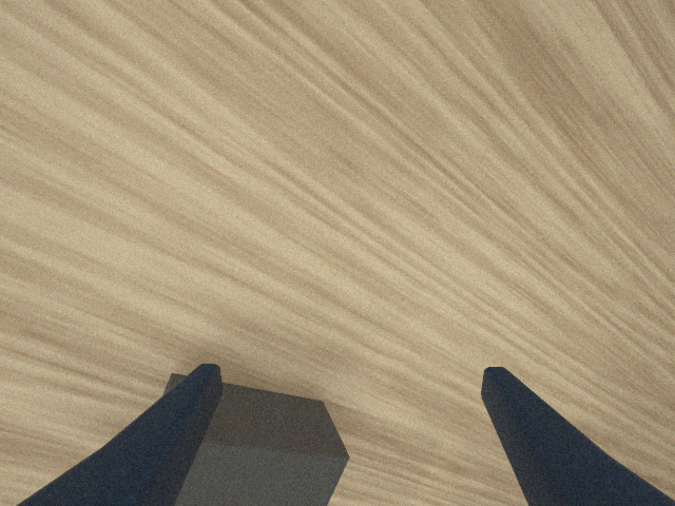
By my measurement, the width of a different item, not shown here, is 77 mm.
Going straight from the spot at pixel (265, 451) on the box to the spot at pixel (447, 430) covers 136 mm.
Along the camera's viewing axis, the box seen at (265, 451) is 152 mm out.
